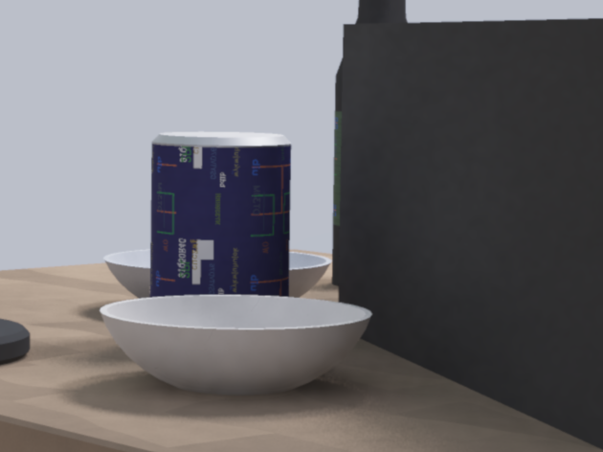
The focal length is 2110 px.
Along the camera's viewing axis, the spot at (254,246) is 109.5 cm out.
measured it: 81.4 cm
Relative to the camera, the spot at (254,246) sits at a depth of 81.4 cm.
